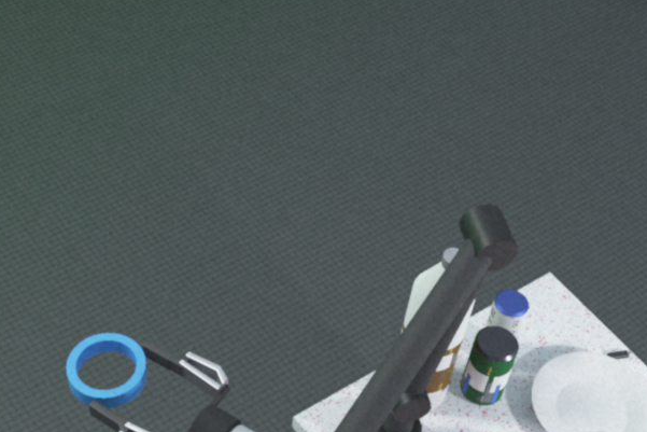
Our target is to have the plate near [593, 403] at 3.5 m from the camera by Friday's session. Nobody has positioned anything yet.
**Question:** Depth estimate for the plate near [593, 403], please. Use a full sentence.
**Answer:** The camera depth at the plate near [593, 403] is 2 m.

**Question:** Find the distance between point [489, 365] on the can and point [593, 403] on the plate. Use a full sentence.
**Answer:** As the crow flies, point [489, 365] on the can to point [593, 403] on the plate is 0.21 m.

